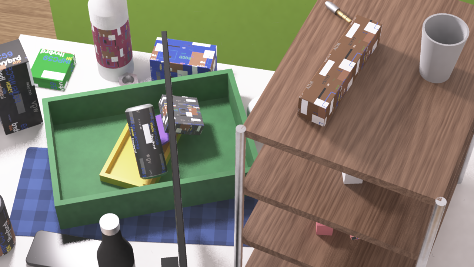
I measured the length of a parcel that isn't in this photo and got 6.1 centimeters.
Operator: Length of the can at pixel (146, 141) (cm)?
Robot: 14 centimeters
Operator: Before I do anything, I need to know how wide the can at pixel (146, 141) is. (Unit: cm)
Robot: 5 centimeters
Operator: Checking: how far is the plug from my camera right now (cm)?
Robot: 142 centimeters
